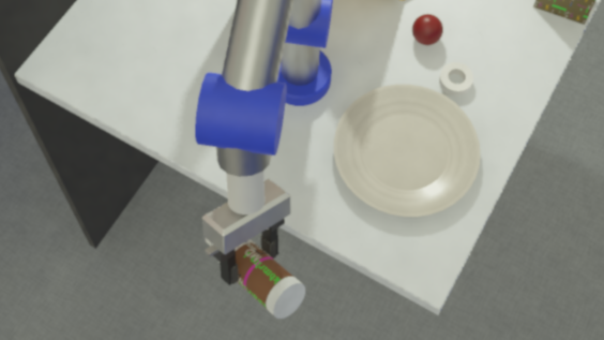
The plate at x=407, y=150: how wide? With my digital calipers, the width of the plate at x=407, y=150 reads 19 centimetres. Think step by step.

Real size ≈ 19.0 cm, as given
So the width is 19.0 cm.
